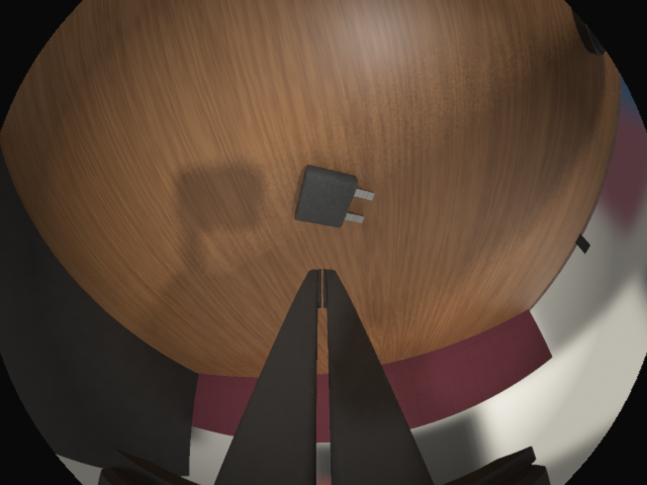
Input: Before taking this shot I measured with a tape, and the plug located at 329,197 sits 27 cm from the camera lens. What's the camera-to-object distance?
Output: 27 cm
